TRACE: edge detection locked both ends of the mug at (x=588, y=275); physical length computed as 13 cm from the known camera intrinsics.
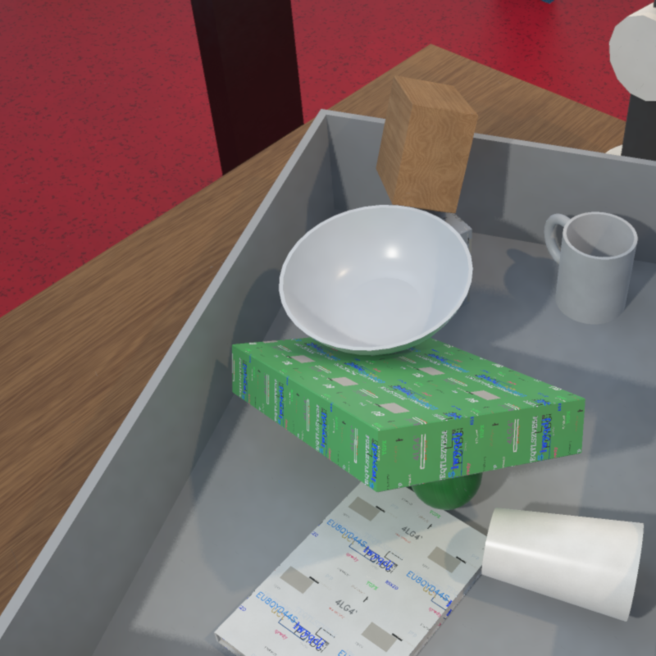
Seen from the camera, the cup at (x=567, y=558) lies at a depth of 85.5 cm.
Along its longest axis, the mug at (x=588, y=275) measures 13 cm.
